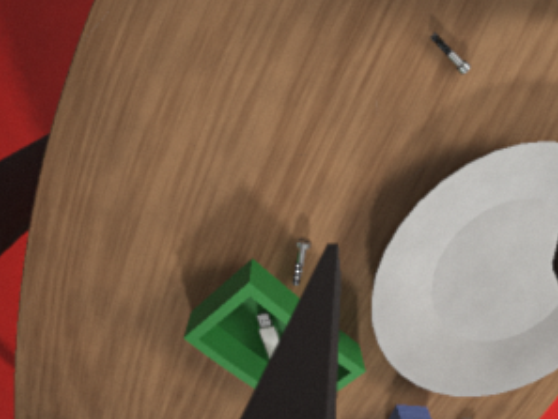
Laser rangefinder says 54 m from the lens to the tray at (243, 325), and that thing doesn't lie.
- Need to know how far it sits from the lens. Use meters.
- Roughly 0.369 m. The 54 m figure must have the wrong number or unit.
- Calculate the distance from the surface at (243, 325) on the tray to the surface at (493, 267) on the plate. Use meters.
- 0.205 m.
